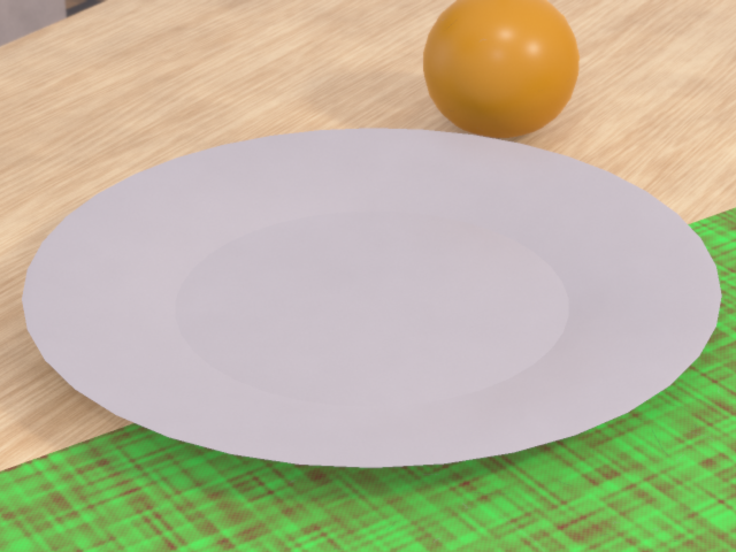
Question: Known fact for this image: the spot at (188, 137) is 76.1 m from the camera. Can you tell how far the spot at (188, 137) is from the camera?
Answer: It looks closer to 76.1 cm, so I'd double-check that 76.1 m.

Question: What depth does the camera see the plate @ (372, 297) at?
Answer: Roughly 62.5 cm.

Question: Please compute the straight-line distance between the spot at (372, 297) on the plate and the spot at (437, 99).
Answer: Roughly 14.7 cm.

